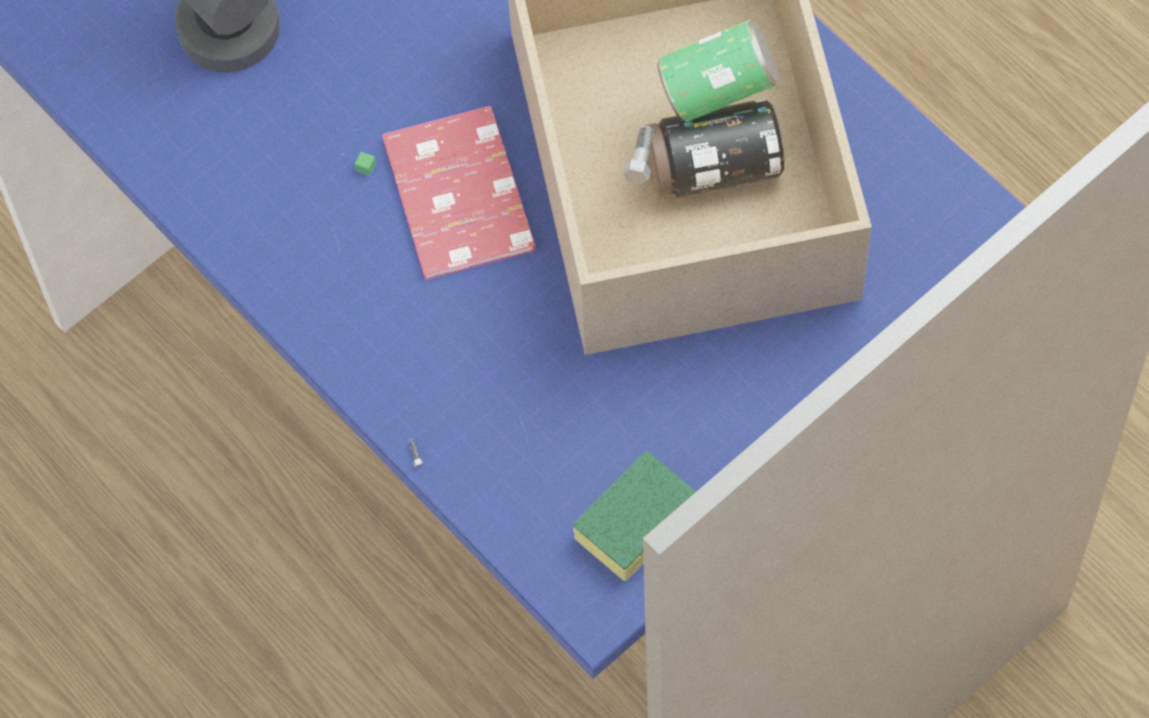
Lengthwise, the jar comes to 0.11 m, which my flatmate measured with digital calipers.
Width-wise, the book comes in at 0.09 m.
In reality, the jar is 0.06 m wide.
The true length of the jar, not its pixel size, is 0.11 m.
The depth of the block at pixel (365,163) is 2.75 m.
